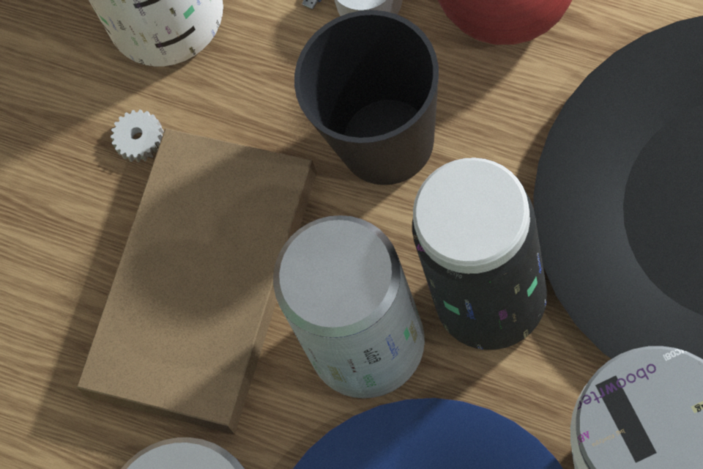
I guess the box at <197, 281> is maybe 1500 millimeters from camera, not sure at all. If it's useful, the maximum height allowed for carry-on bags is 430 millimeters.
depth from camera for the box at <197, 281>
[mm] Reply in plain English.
Estimated at 1120 millimeters.
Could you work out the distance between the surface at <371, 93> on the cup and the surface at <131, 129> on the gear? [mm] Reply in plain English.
About 146 millimeters apart.
